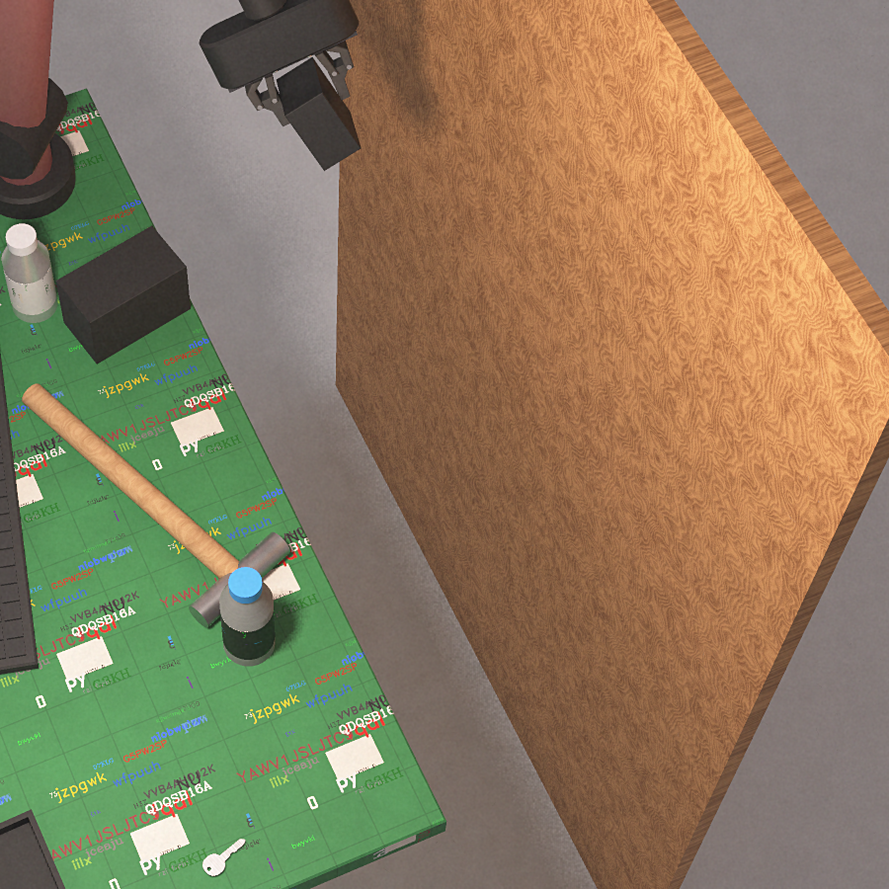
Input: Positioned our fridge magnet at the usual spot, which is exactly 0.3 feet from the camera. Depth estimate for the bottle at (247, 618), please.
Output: 6.1 feet
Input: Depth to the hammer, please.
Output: 6.6 feet
